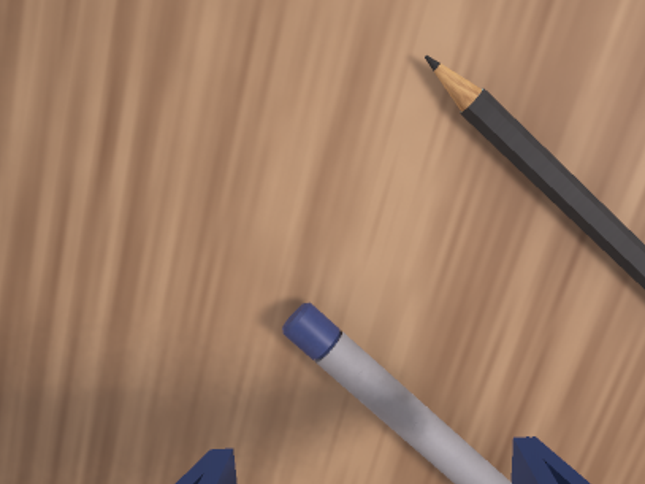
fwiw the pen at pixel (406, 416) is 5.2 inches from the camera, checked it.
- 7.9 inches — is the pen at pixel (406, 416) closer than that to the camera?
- Yep.
